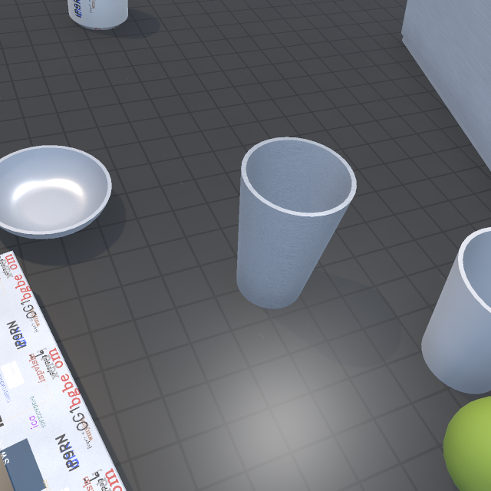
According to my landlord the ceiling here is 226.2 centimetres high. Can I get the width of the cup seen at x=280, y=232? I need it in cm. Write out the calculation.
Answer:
Distance ≈ 35.3 cm
Endpoints: (240, 197), (326, 245)
Apparent size = √((326 - 240)² + (245 - 197)²) = 98 px
Focal length ≈ 560 px
Actual size = distance · apparent size / focal length = 35.3 · 98 / 560 = 6.2 cm
